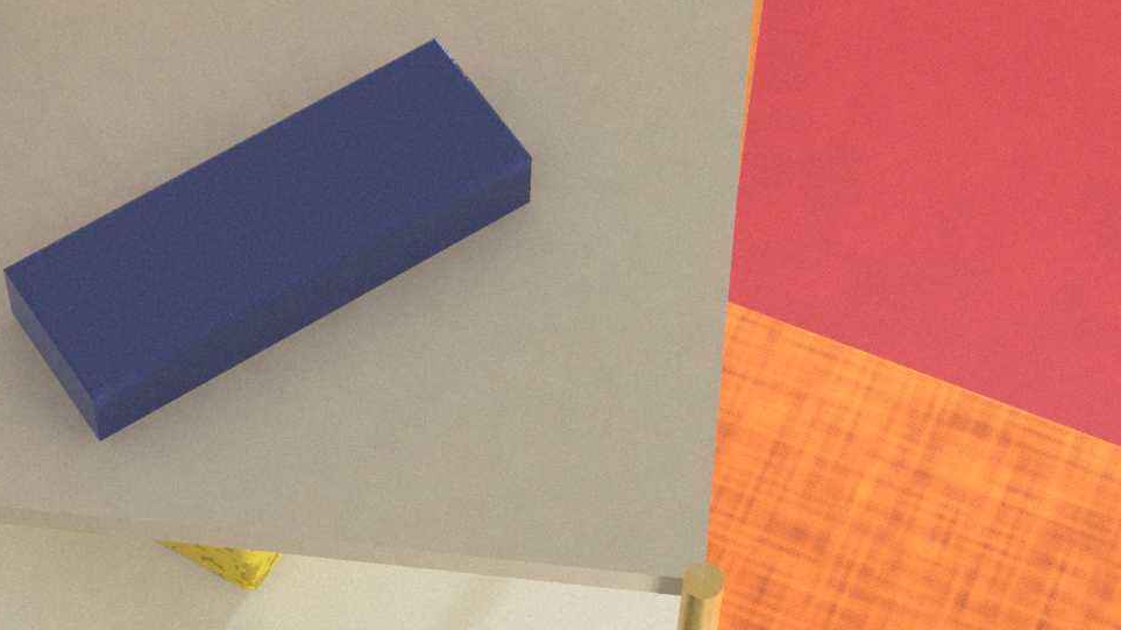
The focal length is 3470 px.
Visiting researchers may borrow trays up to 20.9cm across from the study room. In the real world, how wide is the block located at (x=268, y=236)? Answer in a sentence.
The width across the block located at (x=268, y=236) works out to 4cm.
